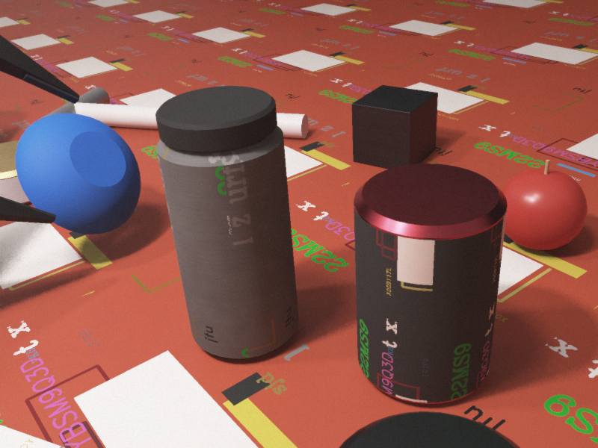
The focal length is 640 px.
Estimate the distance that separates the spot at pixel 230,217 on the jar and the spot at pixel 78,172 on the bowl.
16.7 cm
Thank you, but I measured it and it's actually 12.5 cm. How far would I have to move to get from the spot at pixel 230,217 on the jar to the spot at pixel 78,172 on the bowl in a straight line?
12.5 cm
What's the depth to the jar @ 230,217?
24.3 cm
